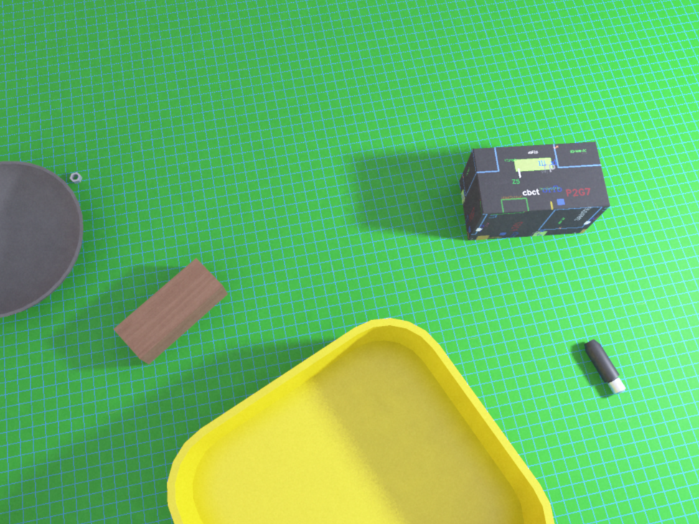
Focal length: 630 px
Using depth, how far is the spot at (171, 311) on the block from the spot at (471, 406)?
28 cm

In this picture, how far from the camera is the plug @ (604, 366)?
58.8 cm

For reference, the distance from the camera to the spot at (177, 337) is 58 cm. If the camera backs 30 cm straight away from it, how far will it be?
88 cm

